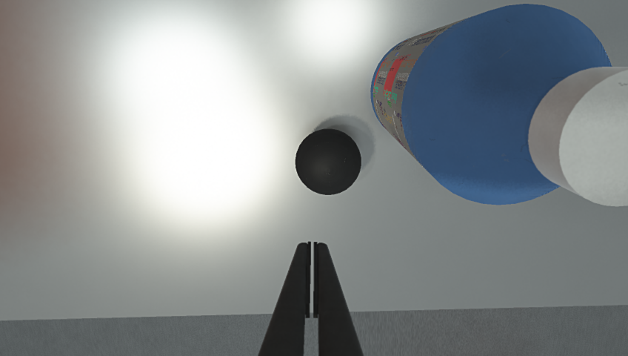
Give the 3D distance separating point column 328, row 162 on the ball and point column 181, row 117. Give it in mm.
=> 112 mm
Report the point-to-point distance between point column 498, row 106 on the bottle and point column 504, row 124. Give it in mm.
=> 6 mm
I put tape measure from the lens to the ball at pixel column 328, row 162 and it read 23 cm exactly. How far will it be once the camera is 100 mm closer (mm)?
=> 130 mm
